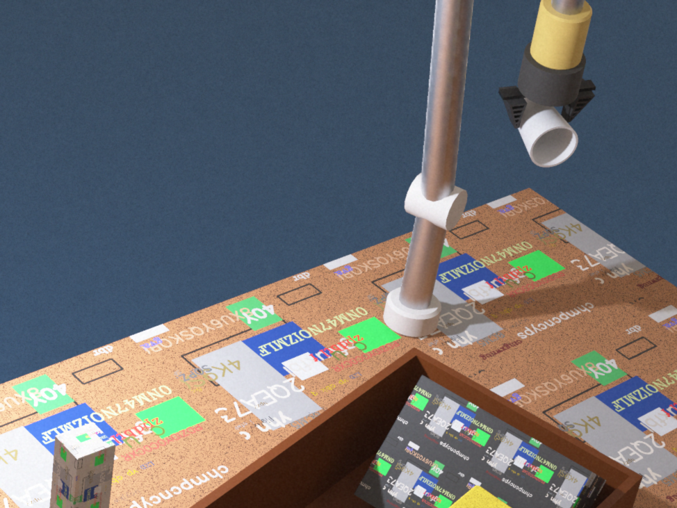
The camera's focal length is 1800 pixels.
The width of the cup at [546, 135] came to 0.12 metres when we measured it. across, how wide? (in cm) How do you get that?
Actual size = 12.0 cm (from the question)
No estimate is needed, so the answer is 12.0 cm.
